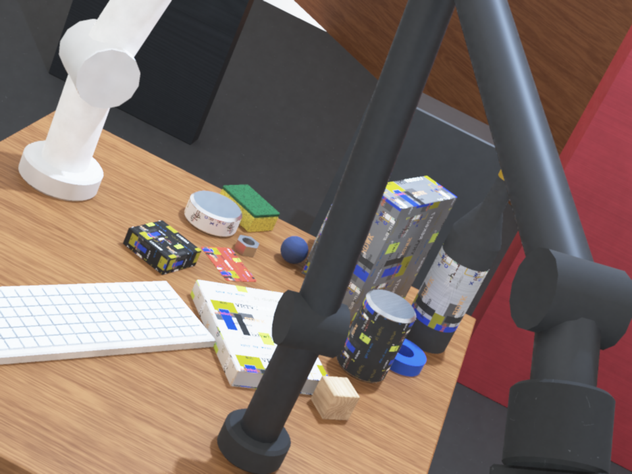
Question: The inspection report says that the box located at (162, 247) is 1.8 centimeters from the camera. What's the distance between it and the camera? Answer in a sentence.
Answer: About 169.3 centimeters, going by the photo. Is 1.8 centimeters a typo?

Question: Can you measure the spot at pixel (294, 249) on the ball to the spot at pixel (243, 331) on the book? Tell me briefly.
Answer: ~27.9 centimeters

